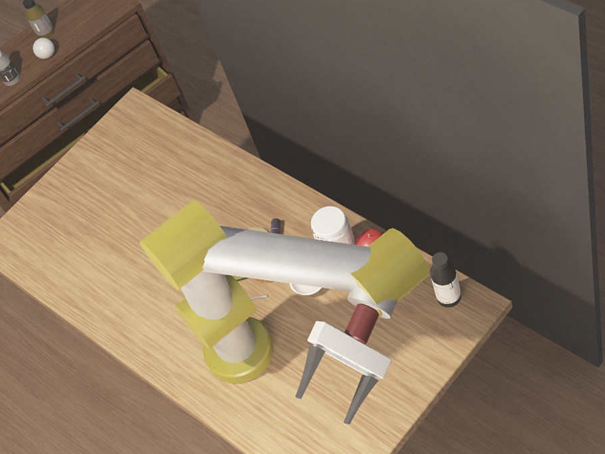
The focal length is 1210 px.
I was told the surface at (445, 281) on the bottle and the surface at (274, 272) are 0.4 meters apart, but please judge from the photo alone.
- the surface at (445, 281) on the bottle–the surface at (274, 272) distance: 0.42 meters
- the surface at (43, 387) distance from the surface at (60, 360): 0.09 meters
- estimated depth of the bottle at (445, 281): 2.34 meters
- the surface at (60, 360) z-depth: 3.43 meters
